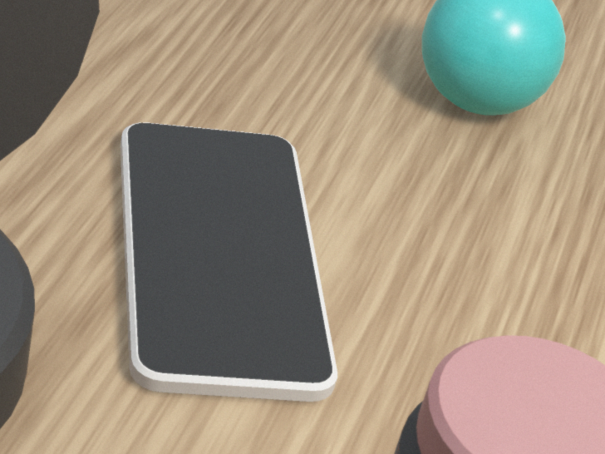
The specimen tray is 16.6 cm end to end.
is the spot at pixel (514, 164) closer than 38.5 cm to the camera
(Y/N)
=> N
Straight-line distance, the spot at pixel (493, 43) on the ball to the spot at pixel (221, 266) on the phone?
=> ~16.2 cm
